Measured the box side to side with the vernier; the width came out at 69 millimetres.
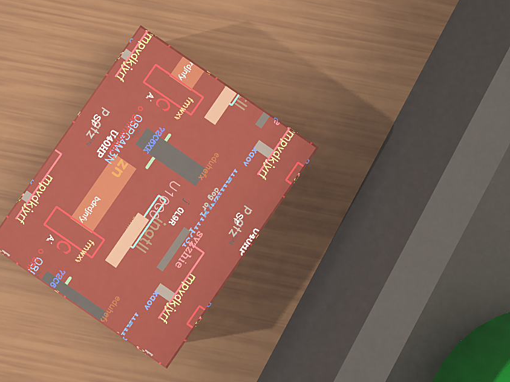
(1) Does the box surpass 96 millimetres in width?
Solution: no
